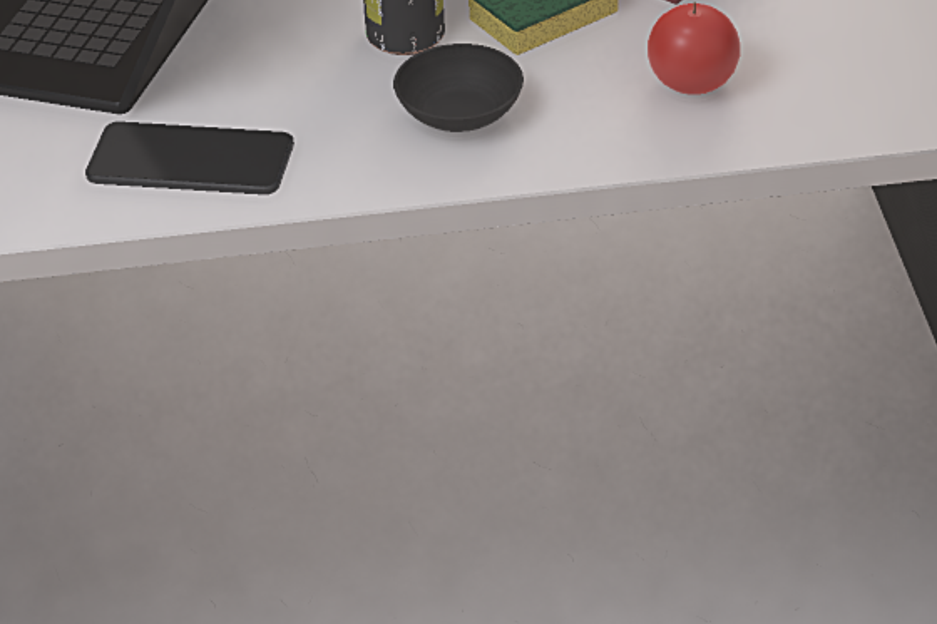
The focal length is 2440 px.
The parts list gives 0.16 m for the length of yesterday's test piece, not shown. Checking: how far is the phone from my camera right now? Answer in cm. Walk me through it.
Actual size ≈ 15.4 cm
Edge pixels: (94, 151), (287, 164)
Size in pixels = sqrt((287 - 94)^2 + (164 - 151)^2) = 193 px
Distance from the camera = focal length * actual size / size in pixels = 2440 * 15.4 / 193 = 194.7 cm
